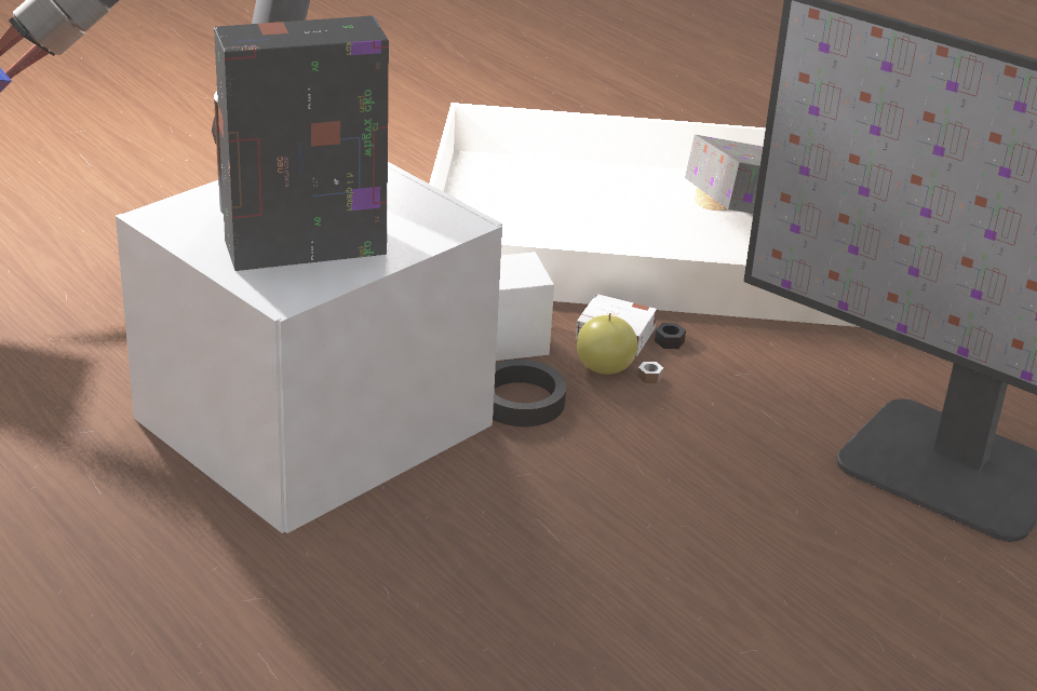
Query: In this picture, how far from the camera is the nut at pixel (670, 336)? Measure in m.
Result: 2.01m
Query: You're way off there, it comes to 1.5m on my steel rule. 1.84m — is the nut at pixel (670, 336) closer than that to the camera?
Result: yes
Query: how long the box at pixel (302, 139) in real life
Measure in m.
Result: 0.18m
